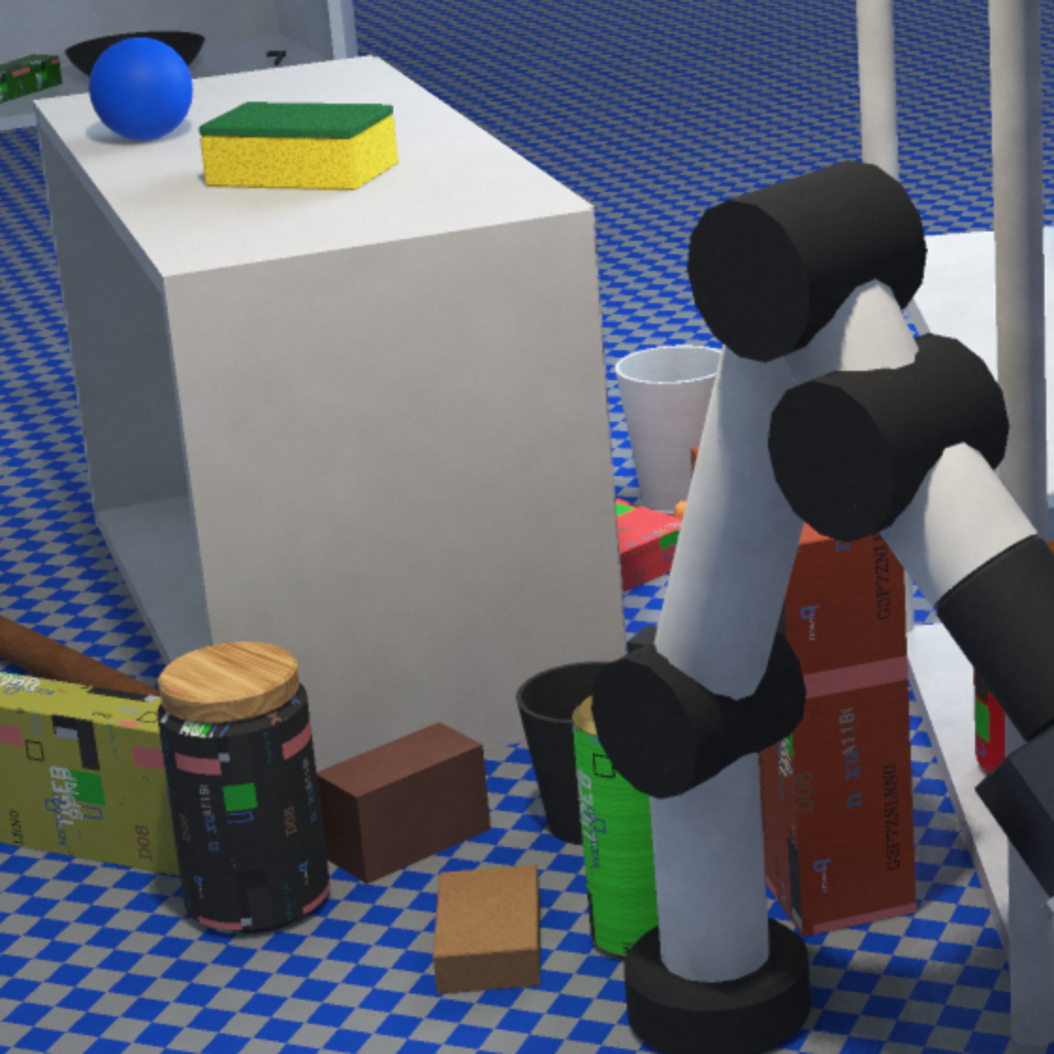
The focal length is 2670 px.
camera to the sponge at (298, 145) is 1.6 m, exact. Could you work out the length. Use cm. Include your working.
Depth ~ 160.0 cm, as given
Edge pixels: (202, 145), (396, 145)
Apparent size = 396 - 202 = 194 px
Physical size = depth * apparent size / focal length = 160.0 * 194 / 2670 = 11.6 cm
